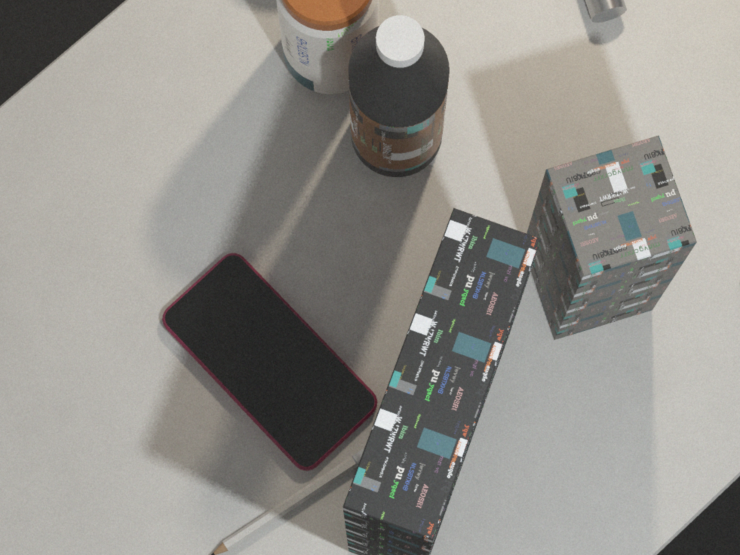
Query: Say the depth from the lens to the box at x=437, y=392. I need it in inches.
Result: Approx. 44.9 inches
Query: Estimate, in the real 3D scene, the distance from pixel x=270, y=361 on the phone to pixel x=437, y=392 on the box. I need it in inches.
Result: Approx. 11.8 inches
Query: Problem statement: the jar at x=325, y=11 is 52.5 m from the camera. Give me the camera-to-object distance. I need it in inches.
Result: Roughly 52.5 inches. The 52.5 m figure must have the wrong number or unit.
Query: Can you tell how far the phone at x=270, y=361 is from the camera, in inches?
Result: Approx. 56 inches
